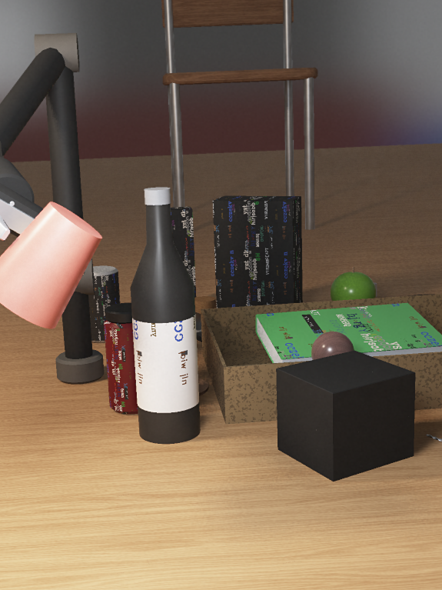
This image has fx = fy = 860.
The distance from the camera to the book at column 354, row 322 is 127 cm.
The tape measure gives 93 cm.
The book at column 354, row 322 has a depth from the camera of 93 cm.
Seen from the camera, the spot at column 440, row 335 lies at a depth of 89 cm.
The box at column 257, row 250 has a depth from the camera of 111 cm.
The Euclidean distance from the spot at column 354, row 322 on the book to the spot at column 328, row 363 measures 21 cm.
